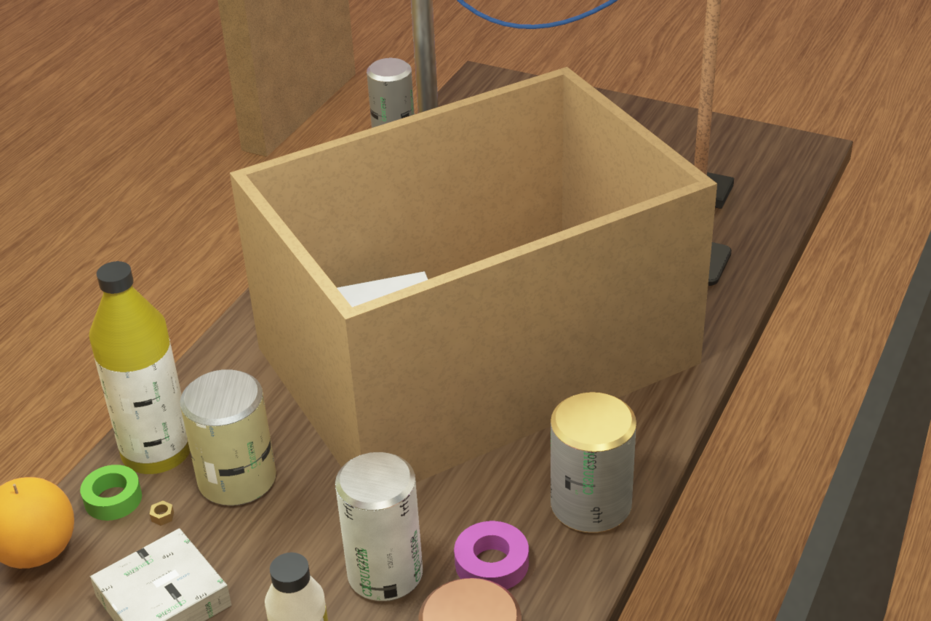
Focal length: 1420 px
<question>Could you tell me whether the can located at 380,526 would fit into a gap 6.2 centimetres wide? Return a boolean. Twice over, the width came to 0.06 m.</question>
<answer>True</answer>
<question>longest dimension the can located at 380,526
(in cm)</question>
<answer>Roughly 12.3 centimetres</answer>
